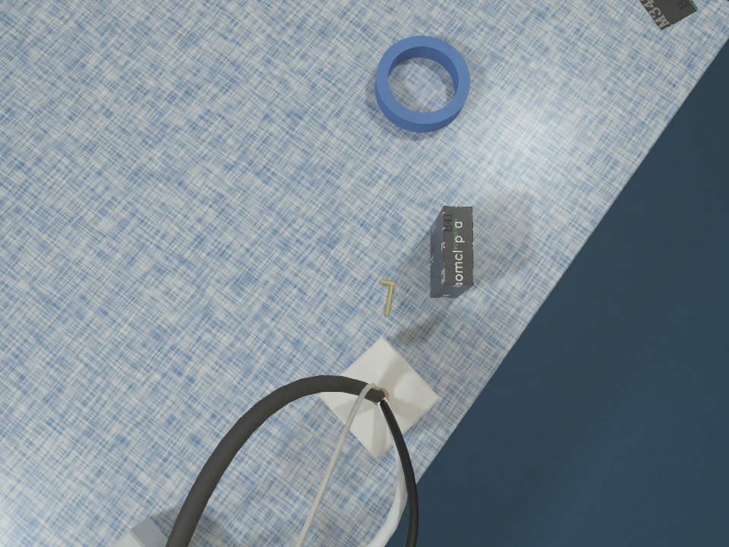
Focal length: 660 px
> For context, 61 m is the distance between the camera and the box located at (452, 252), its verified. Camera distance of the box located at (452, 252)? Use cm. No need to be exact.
I think there's been a mix-up: it looks like 61 cm, not 61 m.
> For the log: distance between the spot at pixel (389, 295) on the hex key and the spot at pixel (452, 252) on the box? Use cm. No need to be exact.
~10 cm.
